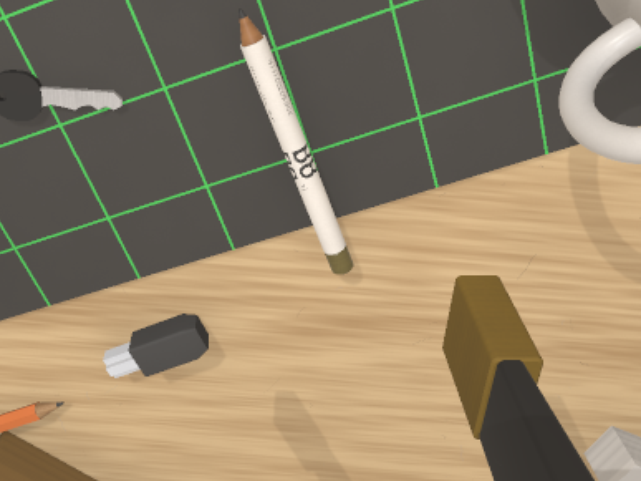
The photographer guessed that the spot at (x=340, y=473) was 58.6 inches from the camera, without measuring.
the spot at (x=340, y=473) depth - 14.7 inches
